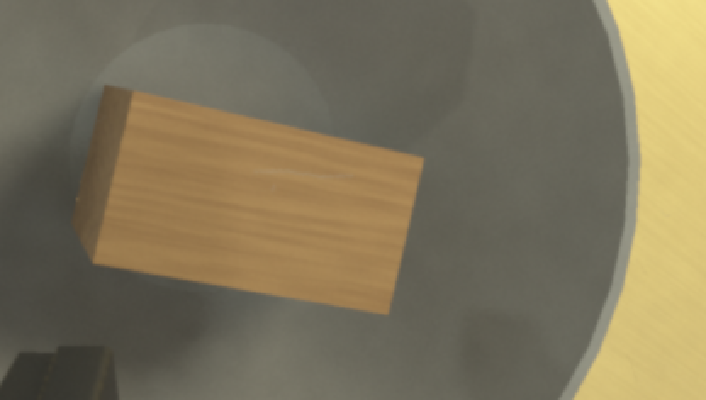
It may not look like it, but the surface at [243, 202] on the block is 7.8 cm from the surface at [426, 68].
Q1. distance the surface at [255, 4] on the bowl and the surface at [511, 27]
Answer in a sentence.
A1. The Euclidean distance from the surface at [255, 4] on the bowl to the surface at [511, 27] measures 6.6 cm.

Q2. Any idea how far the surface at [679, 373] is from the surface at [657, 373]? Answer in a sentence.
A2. A string stretched from the surface at [679, 373] to the surface at [657, 373] would measure 0.8 cm.

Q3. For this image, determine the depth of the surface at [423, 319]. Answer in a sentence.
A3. The camera sees the surface at [423, 319] at a depth of 27.4 cm.

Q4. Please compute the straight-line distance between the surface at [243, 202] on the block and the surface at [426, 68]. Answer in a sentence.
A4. The vector from the surface at [243, 202] on the block to the surface at [426, 68] has a length of 7.8 cm.

